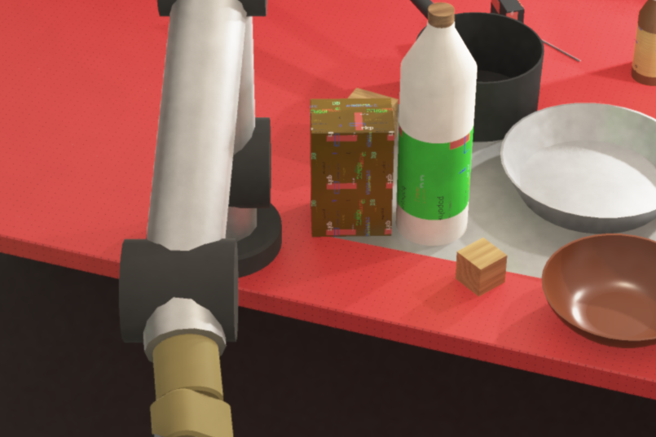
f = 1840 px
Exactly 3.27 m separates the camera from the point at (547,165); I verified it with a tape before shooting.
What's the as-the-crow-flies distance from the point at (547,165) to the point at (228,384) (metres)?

It comes to 1.42 m.

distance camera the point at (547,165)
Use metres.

Depth: 3.27 m.

